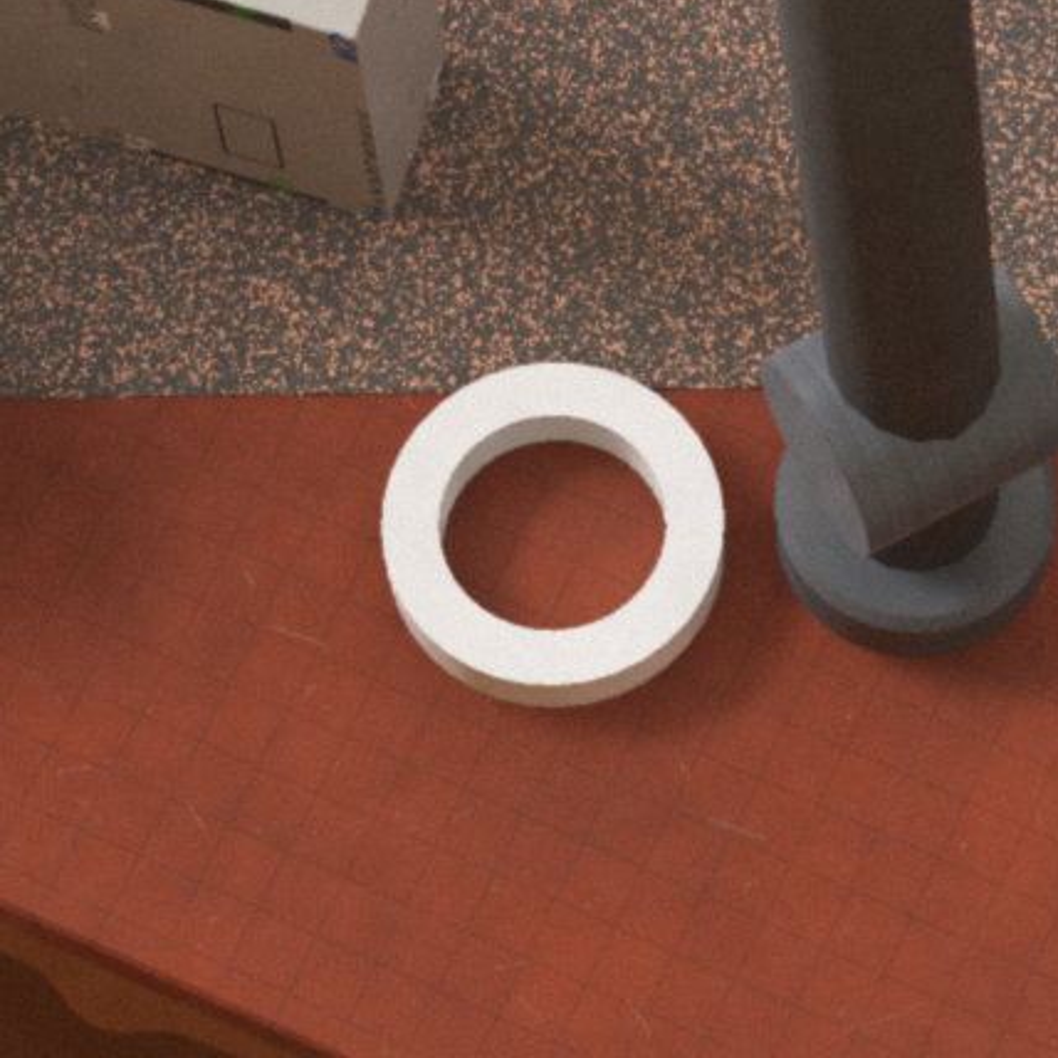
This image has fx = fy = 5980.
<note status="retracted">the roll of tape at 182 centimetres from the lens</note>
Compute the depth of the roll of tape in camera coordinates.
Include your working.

Physical size: about 11.2 cm
Edge pixels: (384, 535), (723, 535)
Apparent size = 723 - 384 = 339 px
Distance = focal length * physical size / apparent size = 5980 * 11.2 / 339 = 197.6 cm
